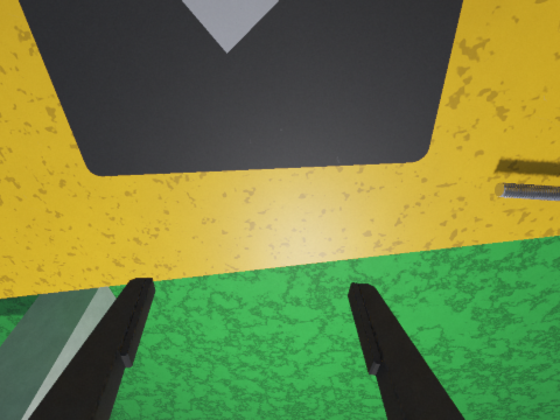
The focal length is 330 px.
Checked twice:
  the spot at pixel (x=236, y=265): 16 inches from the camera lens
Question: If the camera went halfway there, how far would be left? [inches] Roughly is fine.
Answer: 8 inches

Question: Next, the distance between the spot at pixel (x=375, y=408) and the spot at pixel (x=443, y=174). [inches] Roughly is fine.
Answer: 95 inches

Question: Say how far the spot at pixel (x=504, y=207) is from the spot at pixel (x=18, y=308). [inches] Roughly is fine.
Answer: 91 inches

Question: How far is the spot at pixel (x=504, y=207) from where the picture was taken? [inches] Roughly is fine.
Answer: 14 inches

